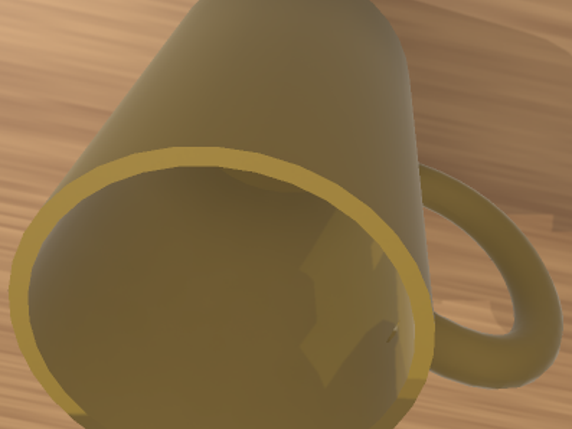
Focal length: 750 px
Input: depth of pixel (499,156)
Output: 206 mm
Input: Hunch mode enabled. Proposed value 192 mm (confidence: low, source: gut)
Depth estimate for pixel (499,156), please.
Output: 206 mm
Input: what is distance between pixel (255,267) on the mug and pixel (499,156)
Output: 76 mm
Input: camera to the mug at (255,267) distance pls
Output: 184 mm
